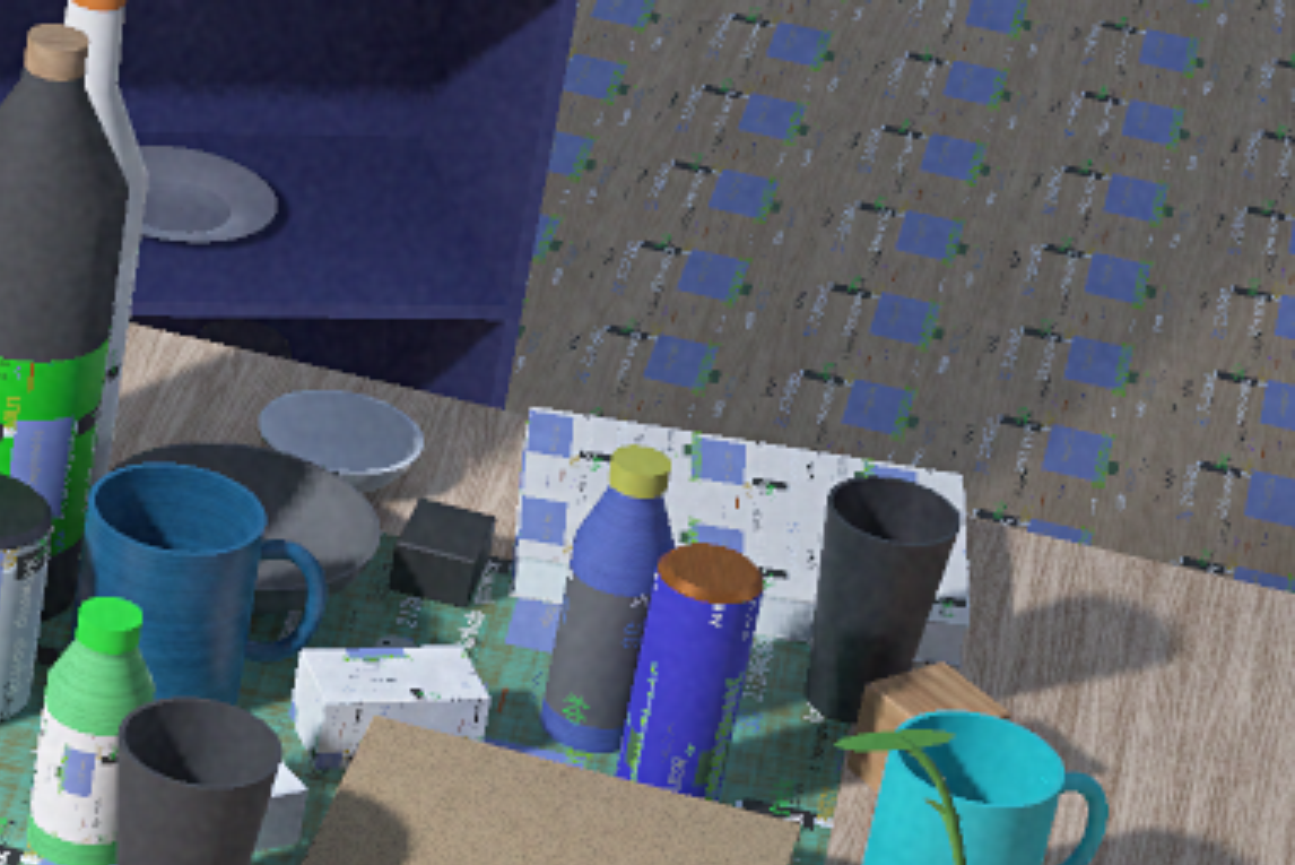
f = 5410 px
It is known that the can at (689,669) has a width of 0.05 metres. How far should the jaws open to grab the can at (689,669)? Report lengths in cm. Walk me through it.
Real size = 5.0 cm (given)
So the width is 5.0 cm.
